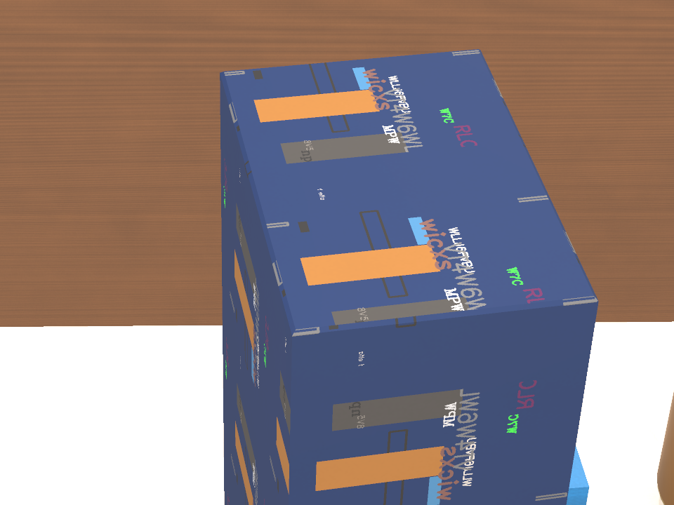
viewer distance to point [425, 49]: 94.6 centimeters
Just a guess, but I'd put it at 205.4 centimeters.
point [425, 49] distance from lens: 94.6 centimeters
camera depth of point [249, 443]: 43.9 centimeters
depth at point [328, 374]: 36.3 centimeters
